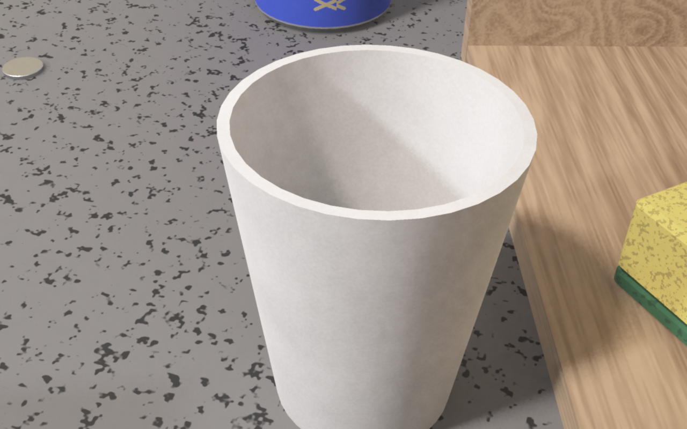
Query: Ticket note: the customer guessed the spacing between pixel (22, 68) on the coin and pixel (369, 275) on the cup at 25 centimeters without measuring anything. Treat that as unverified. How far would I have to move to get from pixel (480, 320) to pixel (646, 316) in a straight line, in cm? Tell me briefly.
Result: Estimated: 5.2 centimetres.
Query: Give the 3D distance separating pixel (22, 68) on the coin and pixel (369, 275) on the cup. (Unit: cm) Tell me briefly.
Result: Looks like 28 centimetres.
